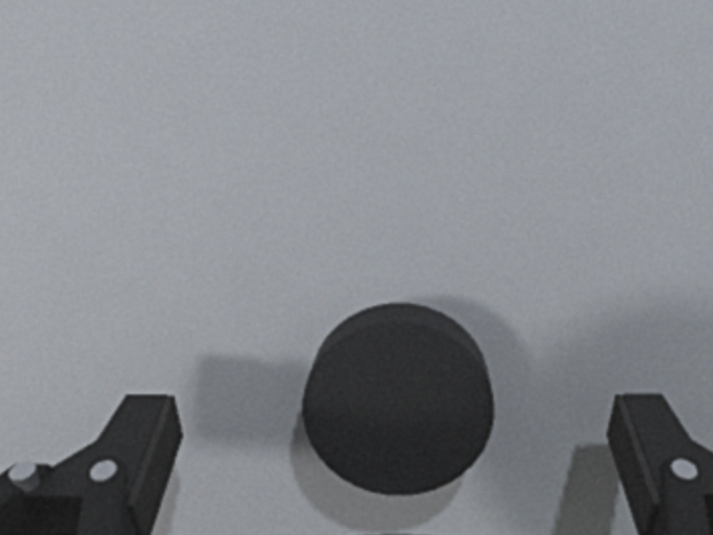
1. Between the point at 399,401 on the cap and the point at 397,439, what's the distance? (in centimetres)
approx. 1 centimetre
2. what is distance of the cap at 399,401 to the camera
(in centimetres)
approx. 16.3 centimetres
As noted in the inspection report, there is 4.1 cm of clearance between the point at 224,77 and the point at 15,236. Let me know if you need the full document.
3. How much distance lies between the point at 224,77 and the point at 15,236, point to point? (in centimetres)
4.1 centimetres
